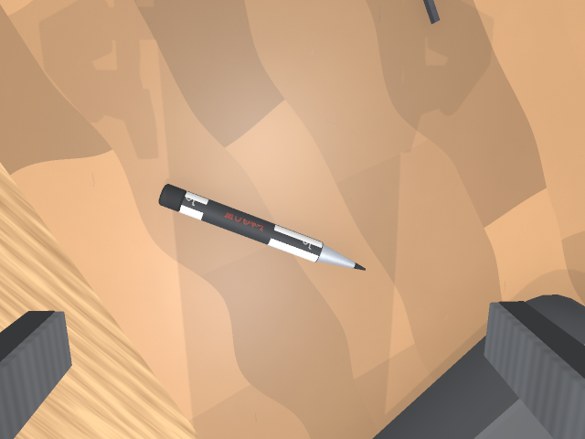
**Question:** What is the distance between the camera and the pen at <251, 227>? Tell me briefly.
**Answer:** Estimated at 20.9 cm.

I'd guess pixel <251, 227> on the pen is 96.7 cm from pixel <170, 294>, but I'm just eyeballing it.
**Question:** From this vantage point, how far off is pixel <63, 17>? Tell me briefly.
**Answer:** About 19.3 cm.

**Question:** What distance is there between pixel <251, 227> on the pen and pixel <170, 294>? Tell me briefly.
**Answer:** 5.8 cm

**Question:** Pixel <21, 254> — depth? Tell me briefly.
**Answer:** Roughly 21.7 cm.

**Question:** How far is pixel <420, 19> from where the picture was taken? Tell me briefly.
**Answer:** Maybe 20.3 cm.

